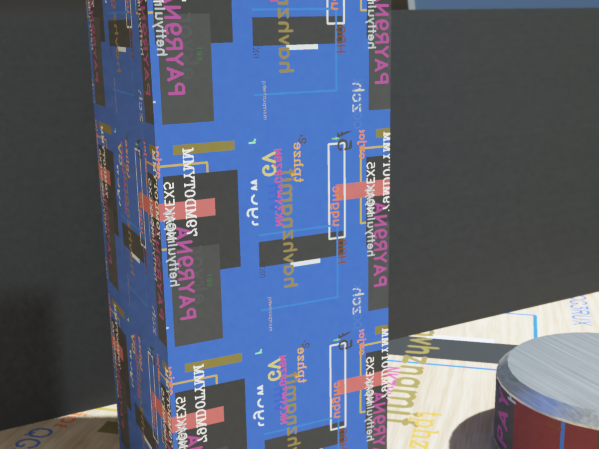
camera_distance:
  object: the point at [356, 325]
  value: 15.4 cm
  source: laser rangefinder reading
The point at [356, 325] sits 15.4 cm from the camera.
